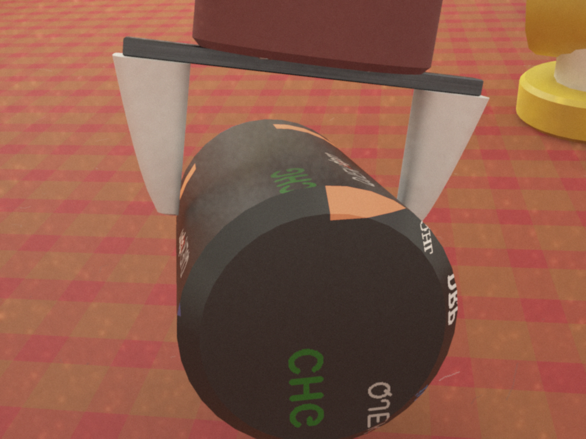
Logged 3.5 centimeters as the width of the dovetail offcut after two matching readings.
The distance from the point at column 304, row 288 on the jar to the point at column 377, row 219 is 3 centimeters.
